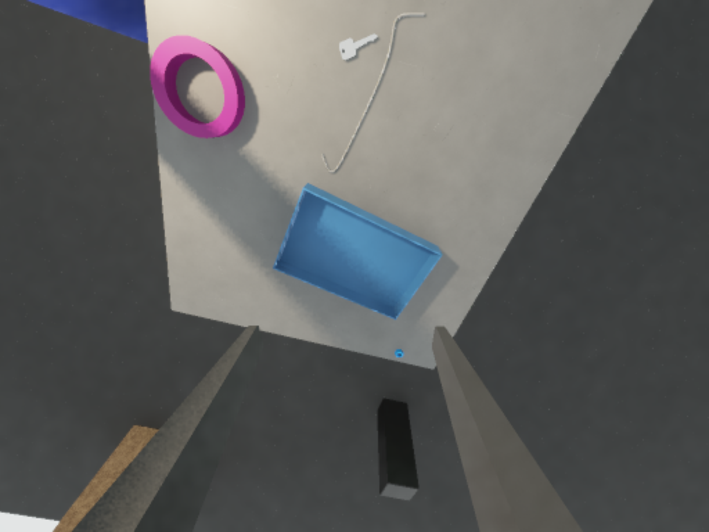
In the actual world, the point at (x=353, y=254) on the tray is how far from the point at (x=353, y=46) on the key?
11.2 inches.
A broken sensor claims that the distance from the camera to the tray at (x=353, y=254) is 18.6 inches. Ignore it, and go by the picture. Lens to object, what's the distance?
18.4 inches.
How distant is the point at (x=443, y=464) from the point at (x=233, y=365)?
102.4 inches.
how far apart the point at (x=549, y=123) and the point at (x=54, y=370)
109.8 inches.
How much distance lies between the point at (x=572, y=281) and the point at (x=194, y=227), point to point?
61.4 inches.
